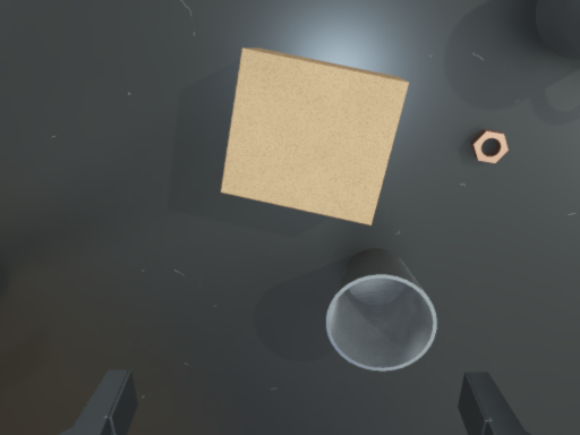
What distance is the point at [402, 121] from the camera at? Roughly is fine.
0.45 m
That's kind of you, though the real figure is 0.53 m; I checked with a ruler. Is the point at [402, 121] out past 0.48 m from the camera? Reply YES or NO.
YES
